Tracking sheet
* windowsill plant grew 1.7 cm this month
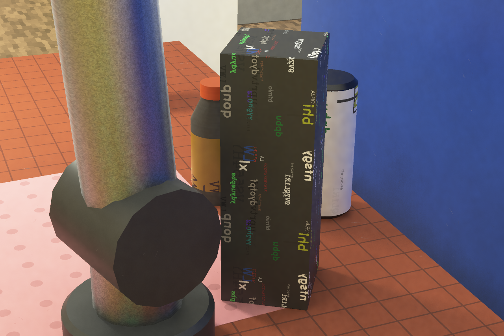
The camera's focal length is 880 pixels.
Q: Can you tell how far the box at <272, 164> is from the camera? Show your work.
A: Real size: about 21.6 cm
Edges: (262, 305), (275, 29)
Size in pixels = sqrt((275 - 262)^2 + (305 - 29)^2) = 276 px
Depth = focal length * real size / size in pixels = 880 * 21.6 / 276 = 68.9 cm
